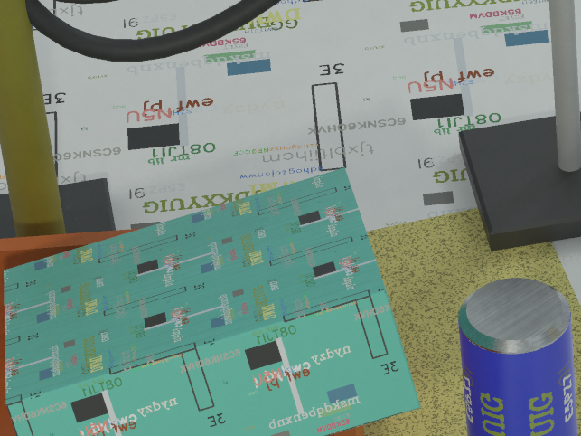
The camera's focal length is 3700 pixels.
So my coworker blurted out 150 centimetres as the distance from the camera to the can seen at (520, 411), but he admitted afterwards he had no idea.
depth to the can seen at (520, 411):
174 centimetres
